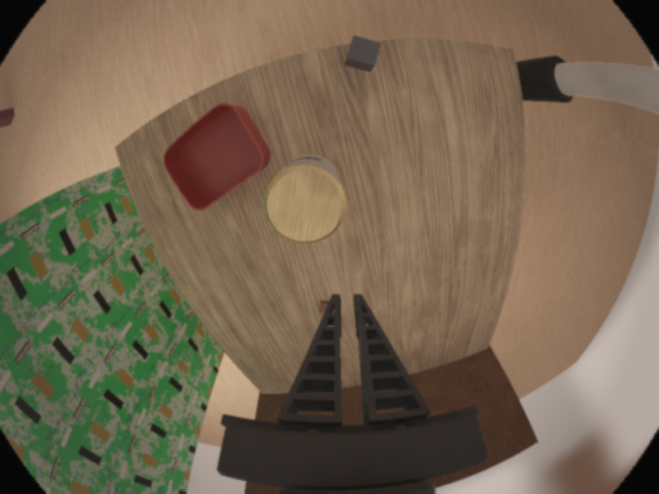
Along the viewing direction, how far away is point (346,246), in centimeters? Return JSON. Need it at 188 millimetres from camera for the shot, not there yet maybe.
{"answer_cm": 34.5}
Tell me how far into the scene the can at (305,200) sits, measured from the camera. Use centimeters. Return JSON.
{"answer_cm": 19.7}
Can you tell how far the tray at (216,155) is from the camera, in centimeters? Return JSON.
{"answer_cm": 27}
